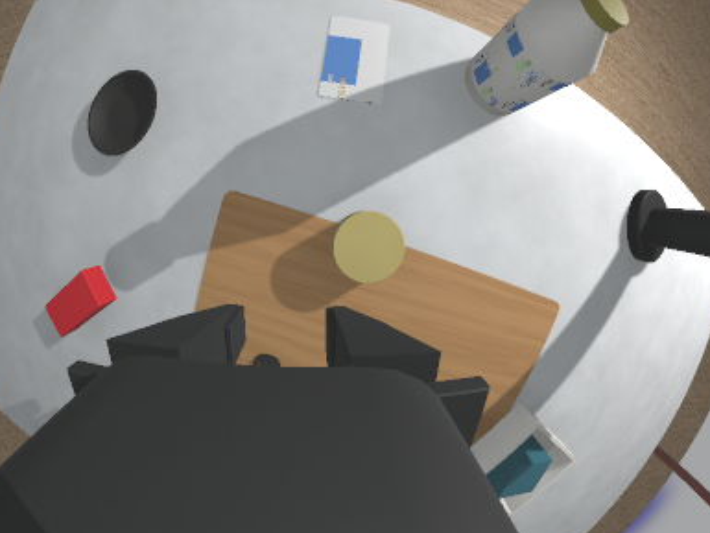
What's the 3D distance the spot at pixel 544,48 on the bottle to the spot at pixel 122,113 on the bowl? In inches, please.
13.8 in
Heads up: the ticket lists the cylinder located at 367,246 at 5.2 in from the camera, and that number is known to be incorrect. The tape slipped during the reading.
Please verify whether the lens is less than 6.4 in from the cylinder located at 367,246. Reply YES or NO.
NO
